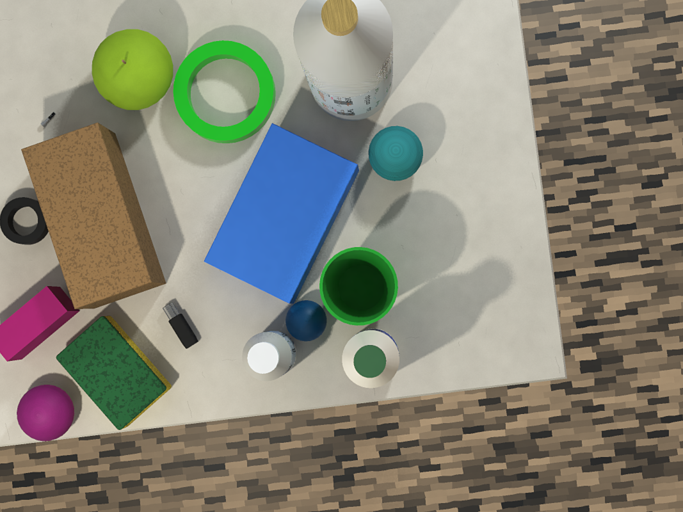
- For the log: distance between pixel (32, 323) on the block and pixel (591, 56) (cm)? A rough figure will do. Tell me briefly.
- I get 102 cm.
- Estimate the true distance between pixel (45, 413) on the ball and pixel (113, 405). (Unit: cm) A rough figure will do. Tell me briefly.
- It comes to 7 cm.
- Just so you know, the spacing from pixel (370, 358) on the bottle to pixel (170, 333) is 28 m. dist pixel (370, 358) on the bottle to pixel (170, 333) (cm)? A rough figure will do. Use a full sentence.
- It looks closer to 28 cm, so I'd double-check that 28 m.
